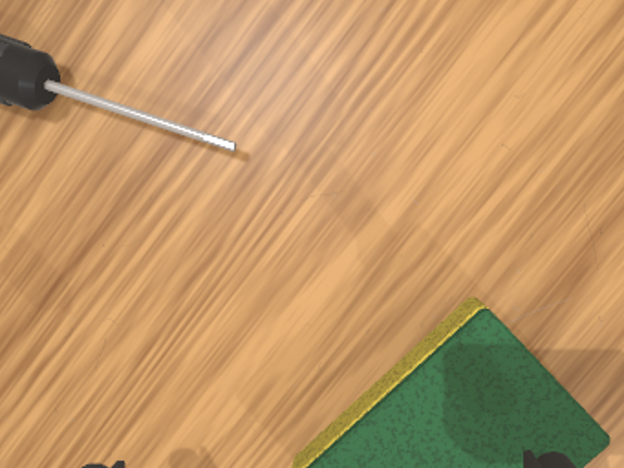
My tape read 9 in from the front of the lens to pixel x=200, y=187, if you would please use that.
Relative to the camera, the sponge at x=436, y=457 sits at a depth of 7.5 in.
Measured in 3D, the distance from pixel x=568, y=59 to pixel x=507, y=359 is 4.7 in.
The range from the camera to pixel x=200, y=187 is 9 in.
